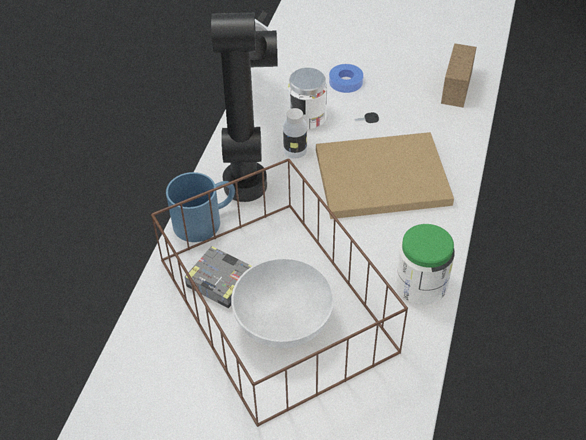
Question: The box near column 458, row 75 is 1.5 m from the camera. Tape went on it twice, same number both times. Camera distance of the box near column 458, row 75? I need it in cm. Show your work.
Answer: Distance = 150.0 cm, as given
Answer: 150.0 cm
